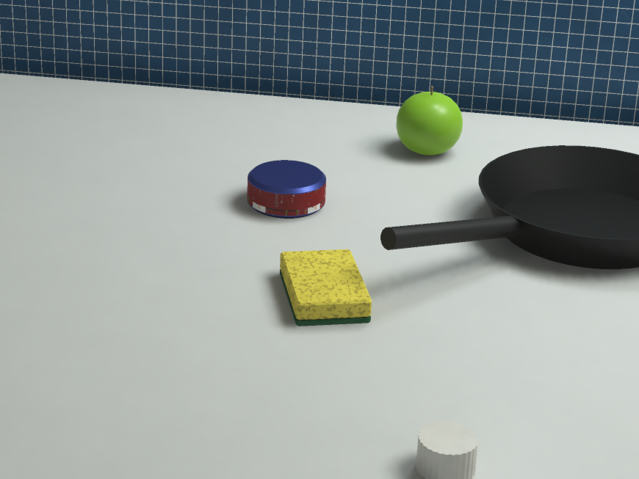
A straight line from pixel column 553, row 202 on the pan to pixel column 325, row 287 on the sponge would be 0.36 meters long.
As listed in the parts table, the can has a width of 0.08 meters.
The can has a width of 0.08 meters.
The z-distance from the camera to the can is 1.49 meters.
